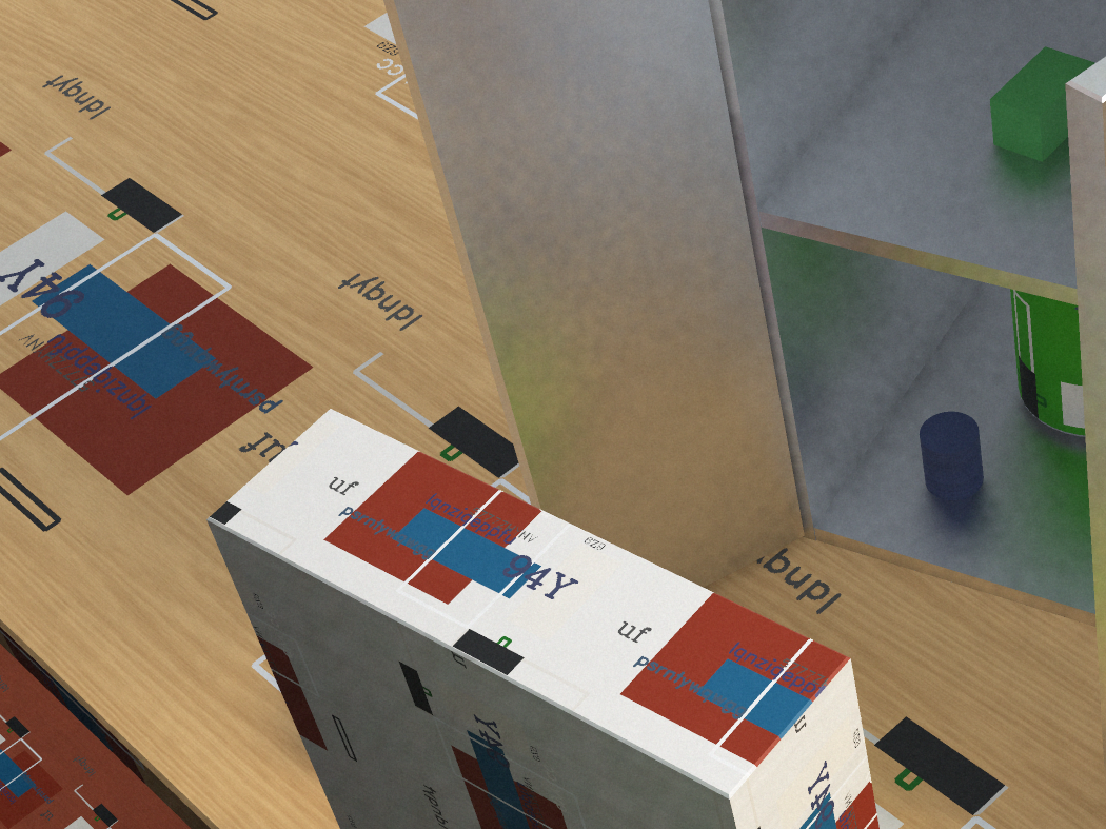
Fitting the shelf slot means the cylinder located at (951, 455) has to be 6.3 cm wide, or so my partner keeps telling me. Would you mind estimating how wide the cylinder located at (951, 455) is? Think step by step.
Distance ≈ 103.3 cm
Edges: (922, 458), (981, 453)
Apparent span = √((981 − 922)² + (458 − 453)²) = 59 px
Focal length ≈ 2370 px
Actual span = distance × apparent span / focal length = 103.3 × 59 / 2370 = 2.6 cm
